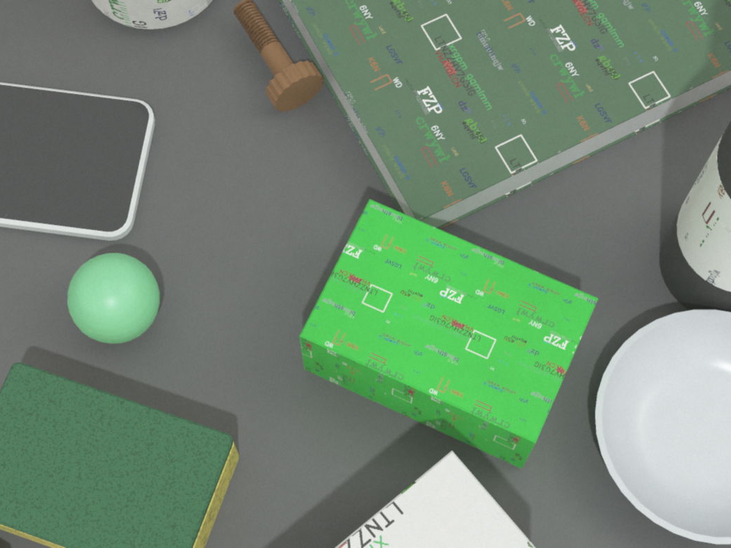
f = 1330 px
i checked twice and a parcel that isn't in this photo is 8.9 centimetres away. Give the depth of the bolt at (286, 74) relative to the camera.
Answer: Roughly 66.2 centimetres.
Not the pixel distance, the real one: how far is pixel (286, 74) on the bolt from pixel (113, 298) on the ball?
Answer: About 14.5 centimetres, straight-line.
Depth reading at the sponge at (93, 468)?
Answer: The camera is 58.5 centimetres from the sponge at (93, 468).
